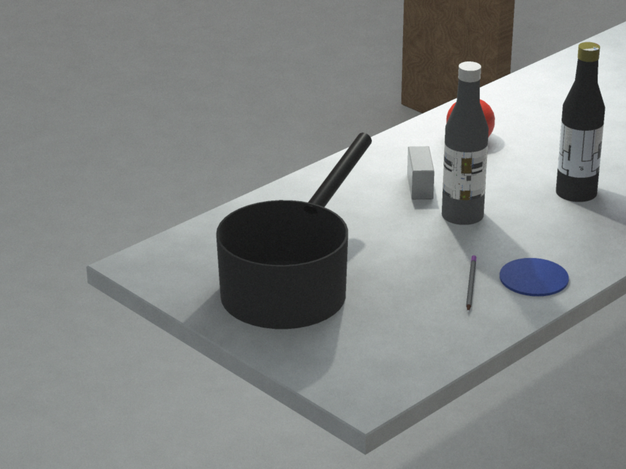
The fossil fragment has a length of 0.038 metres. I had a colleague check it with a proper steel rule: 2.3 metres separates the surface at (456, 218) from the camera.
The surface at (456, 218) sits 2.3 metres from the camera.
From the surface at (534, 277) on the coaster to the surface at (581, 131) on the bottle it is 0.25 metres.
